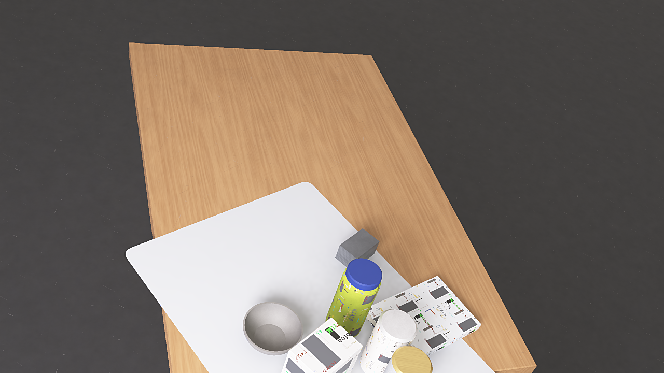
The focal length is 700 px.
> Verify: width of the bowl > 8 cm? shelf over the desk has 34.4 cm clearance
yes
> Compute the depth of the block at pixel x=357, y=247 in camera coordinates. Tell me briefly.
135.1 cm, roughly.
